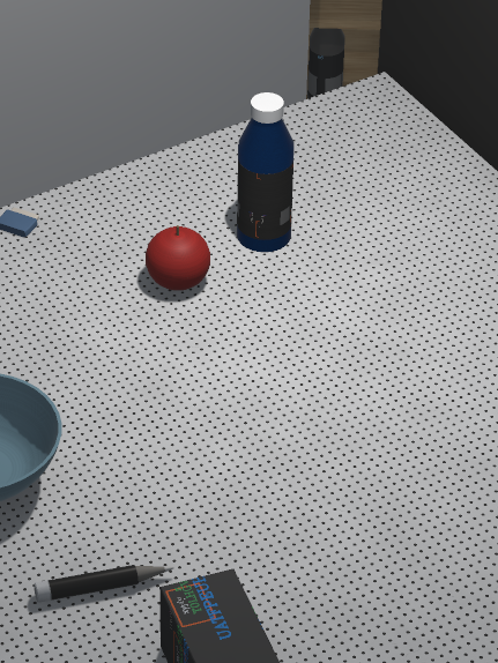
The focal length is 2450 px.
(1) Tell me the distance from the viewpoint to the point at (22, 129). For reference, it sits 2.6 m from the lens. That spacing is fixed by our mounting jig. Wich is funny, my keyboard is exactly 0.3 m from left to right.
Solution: 2.6 m.
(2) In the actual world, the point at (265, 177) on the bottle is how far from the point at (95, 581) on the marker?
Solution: 0.5 m.
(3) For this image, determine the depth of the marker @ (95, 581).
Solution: 2 m.
